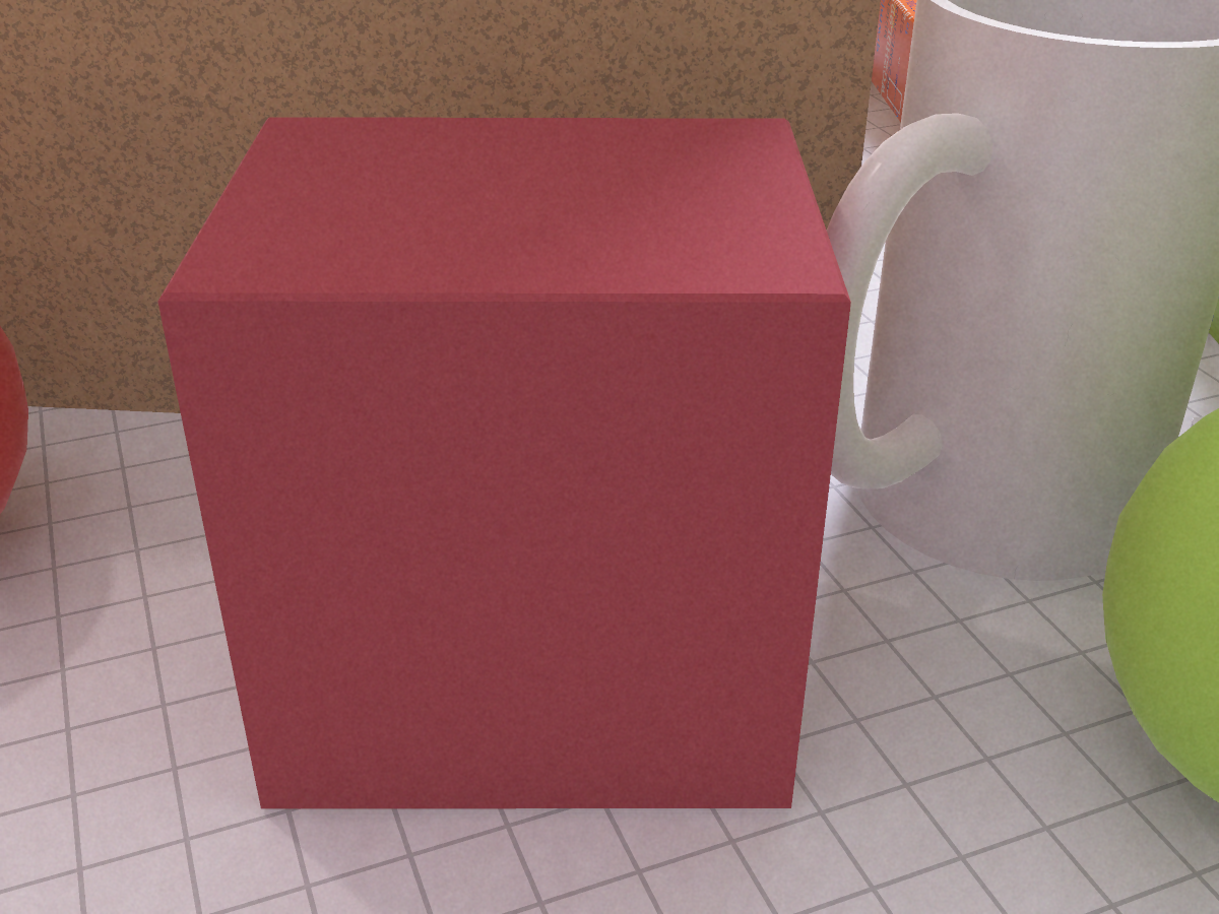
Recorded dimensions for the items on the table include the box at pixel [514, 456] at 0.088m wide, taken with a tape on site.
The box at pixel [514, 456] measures 0.088m across.
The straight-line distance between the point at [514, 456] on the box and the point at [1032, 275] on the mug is 0.11m.
